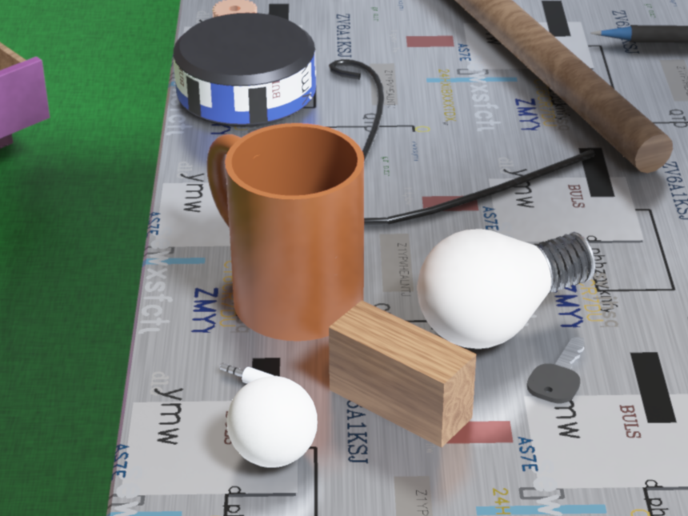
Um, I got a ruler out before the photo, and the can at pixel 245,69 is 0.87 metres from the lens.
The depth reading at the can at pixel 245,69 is 0.87 metres.
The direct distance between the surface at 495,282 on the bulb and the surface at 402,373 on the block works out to 0.063 metres.
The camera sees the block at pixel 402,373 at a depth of 0.667 metres.
